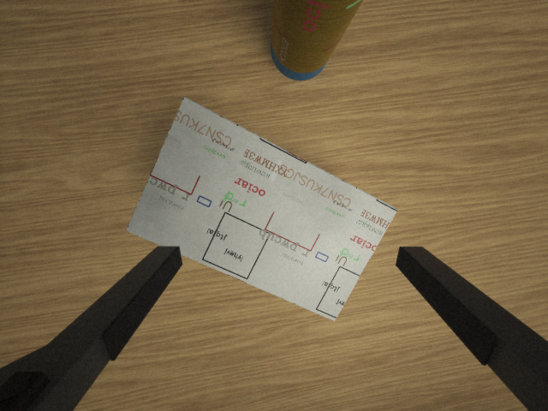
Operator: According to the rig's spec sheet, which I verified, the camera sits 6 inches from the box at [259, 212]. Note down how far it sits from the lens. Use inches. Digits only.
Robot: 6
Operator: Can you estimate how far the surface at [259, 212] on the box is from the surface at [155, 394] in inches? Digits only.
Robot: 12
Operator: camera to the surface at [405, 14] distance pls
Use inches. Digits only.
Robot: 9
